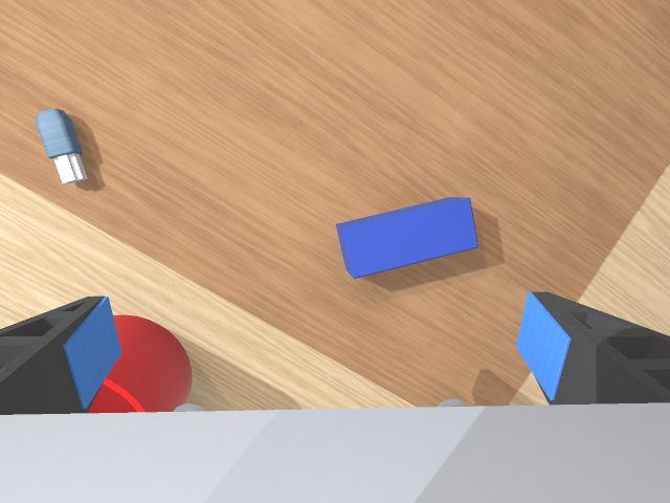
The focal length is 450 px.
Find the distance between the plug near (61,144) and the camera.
Approx. 9.9 inches.
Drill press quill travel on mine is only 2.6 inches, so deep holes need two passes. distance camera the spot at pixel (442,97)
Approx. 11.4 inches.
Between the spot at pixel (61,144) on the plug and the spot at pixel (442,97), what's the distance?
Approx. 9.1 inches.
